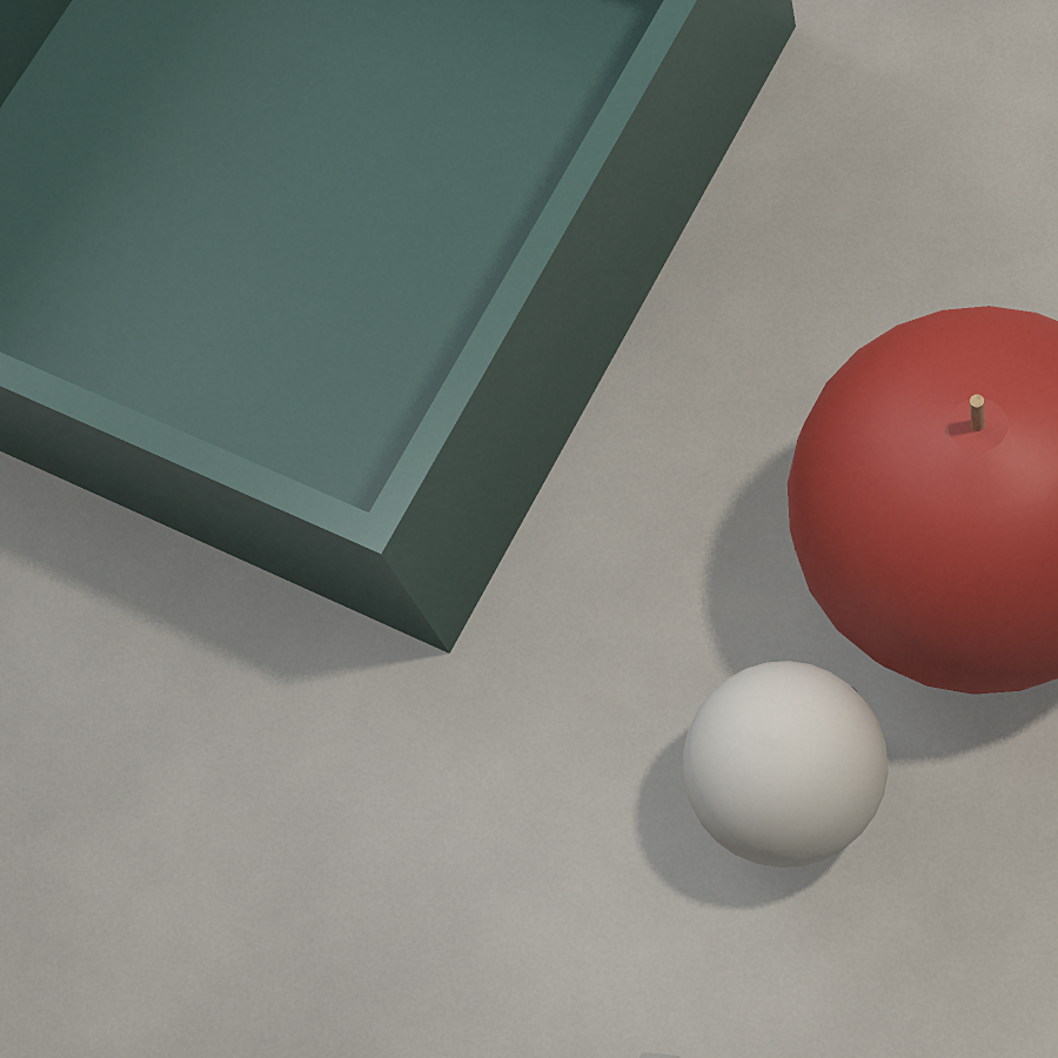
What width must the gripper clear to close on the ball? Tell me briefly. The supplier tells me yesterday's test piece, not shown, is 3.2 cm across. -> 3.9 cm or so.
